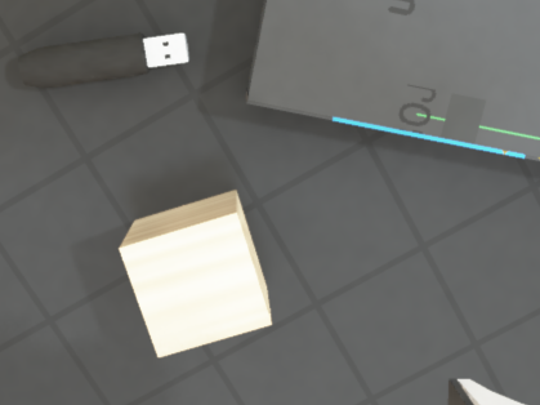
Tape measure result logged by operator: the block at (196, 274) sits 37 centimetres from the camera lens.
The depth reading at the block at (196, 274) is 37 centimetres.
